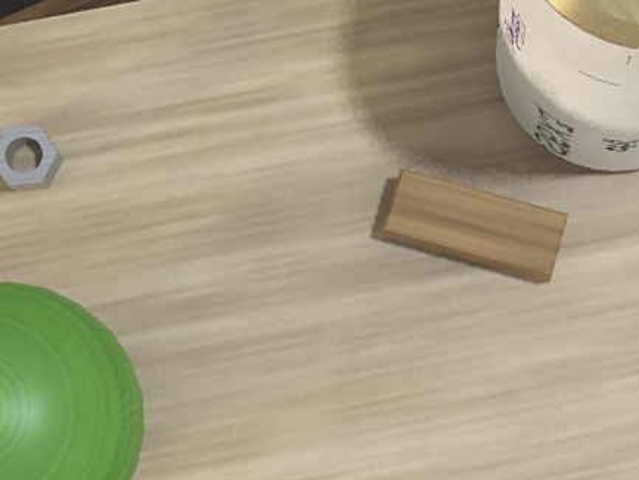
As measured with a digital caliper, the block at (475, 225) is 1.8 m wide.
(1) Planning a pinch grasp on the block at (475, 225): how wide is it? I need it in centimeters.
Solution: About 1.8 centimetres, going by the photo. Is 1.8 m a typo?
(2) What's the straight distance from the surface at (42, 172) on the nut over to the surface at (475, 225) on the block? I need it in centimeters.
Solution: 12 centimetres
